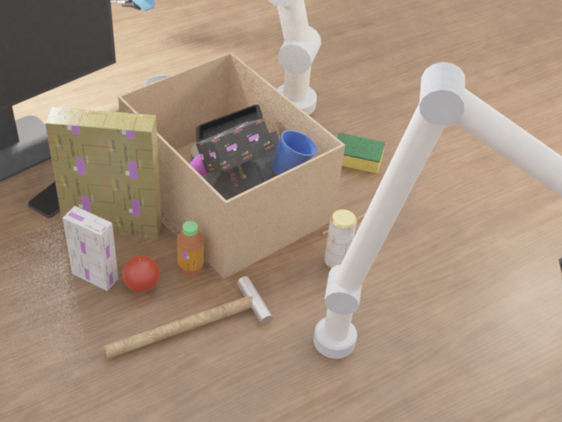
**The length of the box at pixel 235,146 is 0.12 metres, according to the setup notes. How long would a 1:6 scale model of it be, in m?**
Going by the figure you gave, it's 0.02 metres.

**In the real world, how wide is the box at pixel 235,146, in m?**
0.06 metres

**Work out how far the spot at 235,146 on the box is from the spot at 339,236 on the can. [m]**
0.23 metres

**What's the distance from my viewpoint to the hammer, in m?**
The camera is 1.32 metres from the hammer.

